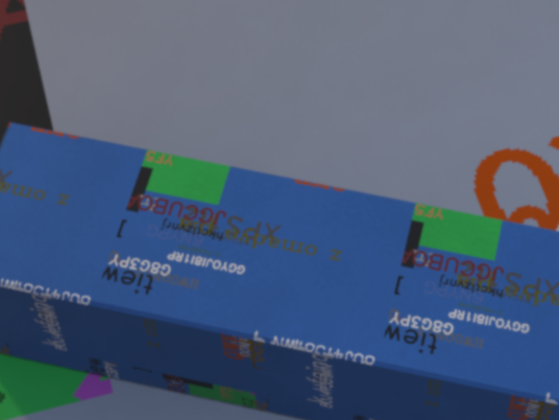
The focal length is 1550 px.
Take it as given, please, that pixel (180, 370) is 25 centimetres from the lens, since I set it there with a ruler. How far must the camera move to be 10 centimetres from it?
15 centimetres
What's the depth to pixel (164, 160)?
approximately 25 centimetres
